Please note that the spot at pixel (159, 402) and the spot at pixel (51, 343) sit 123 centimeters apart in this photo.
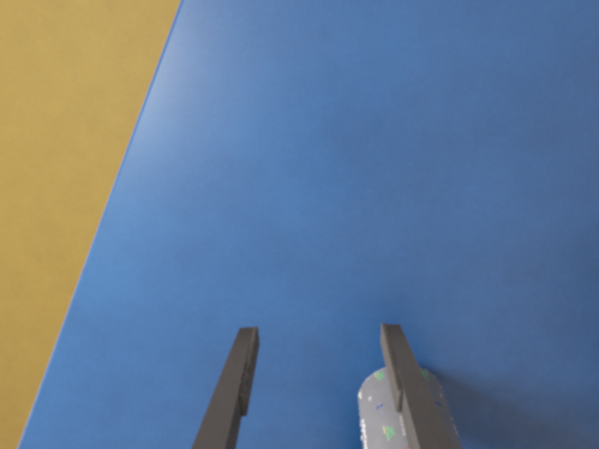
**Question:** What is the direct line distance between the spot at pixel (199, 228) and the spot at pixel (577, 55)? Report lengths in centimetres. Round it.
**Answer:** 24

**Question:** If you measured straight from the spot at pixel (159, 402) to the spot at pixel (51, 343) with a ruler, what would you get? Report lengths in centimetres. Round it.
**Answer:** 123

